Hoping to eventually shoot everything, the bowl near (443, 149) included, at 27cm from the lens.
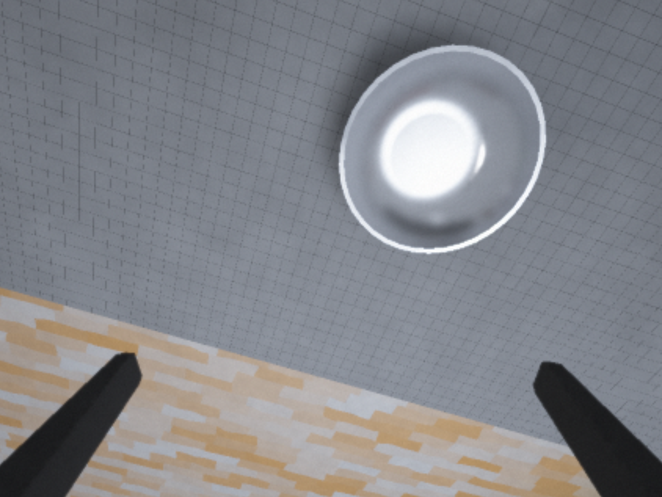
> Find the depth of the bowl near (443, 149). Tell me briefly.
Along the camera's viewing axis, the bowl near (443, 149) is 25.9cm out.
